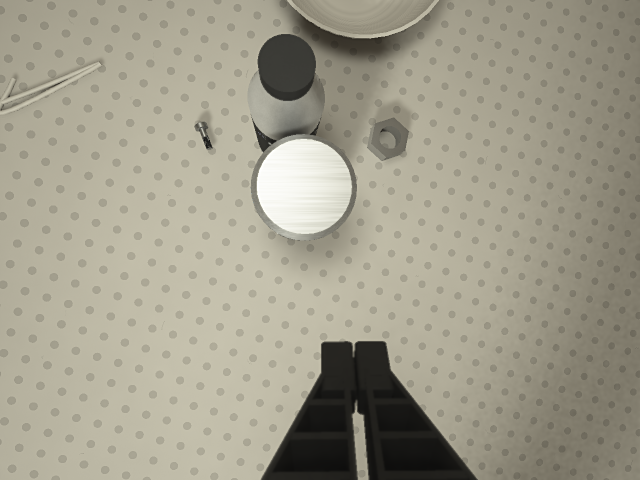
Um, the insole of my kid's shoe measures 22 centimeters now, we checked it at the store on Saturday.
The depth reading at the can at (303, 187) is 23.3 centimeters.
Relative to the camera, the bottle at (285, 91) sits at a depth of 19.7 centimeters.
